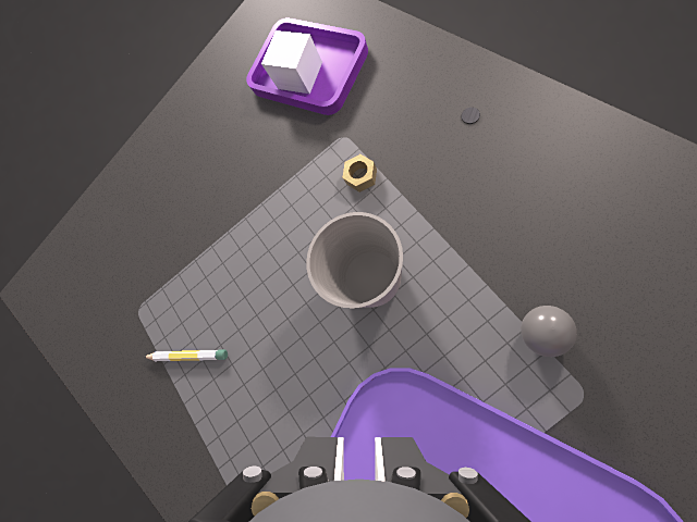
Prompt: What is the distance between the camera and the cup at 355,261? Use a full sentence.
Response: Along the camera's viewing axis, the cup at 355,261 is 43.9 cm out.

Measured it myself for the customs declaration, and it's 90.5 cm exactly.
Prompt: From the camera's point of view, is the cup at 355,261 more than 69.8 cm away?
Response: yes

